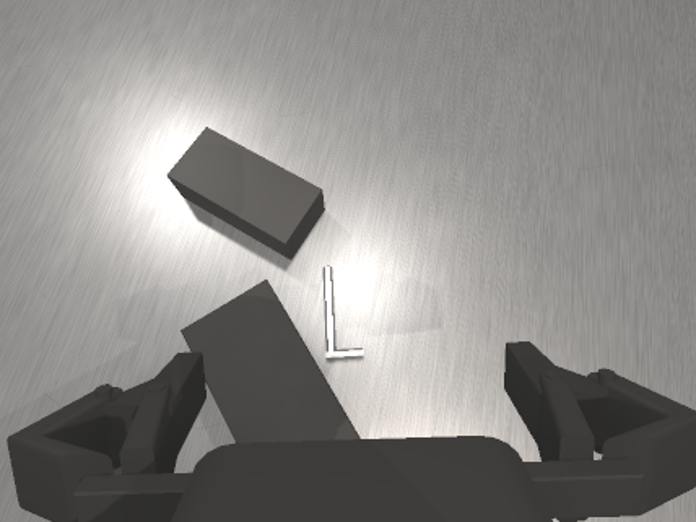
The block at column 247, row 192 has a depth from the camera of 0.36 m.
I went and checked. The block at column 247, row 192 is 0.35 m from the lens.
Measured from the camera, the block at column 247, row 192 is 0.35 m away.
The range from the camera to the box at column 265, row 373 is 0.274 m.
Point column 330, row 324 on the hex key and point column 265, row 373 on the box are 0.09 m apart.
